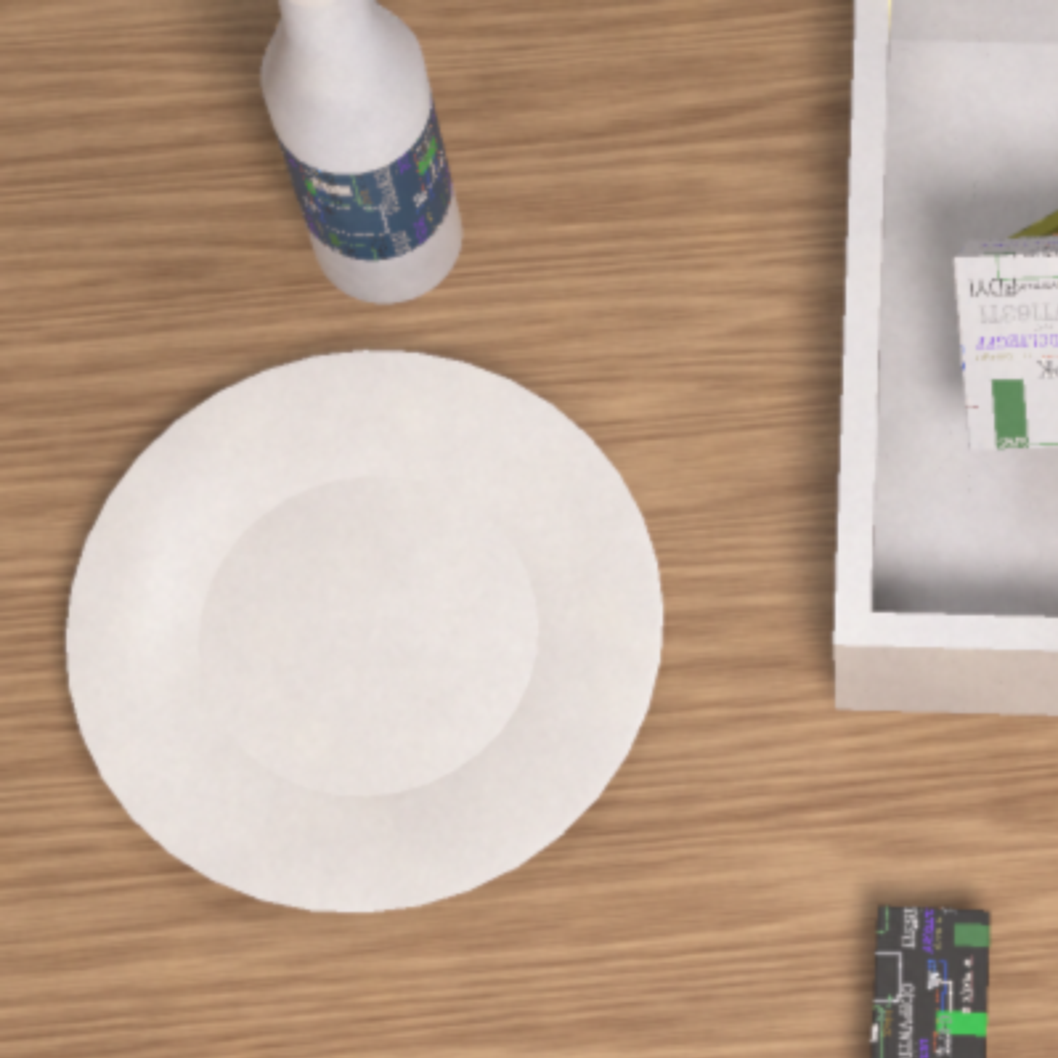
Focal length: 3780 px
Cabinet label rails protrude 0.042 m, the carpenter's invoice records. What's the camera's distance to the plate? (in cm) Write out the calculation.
True size ≈ 22.7 cm
Opposite edges: (67, 631), (661, 631)
Size in the image = 661 - 67 = 594 px
Depth = focal length · true size / size in the image = 3780 · 22.7 / 594 = 144.5 cm
